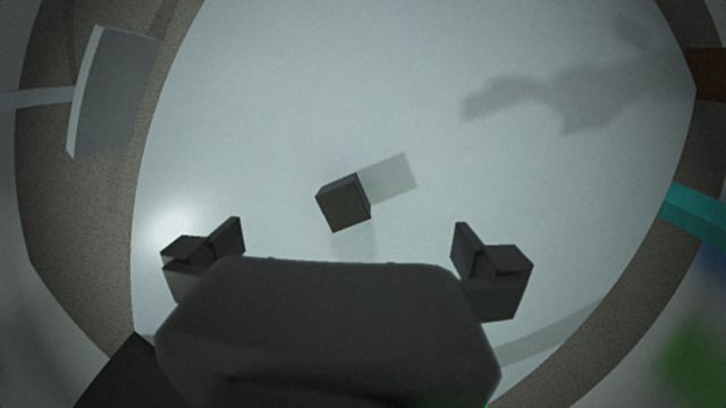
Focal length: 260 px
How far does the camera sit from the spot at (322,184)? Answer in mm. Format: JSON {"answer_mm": 234}
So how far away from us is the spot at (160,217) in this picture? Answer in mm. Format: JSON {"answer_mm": 251}
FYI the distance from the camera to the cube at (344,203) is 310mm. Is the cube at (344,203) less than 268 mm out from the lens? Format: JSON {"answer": false}
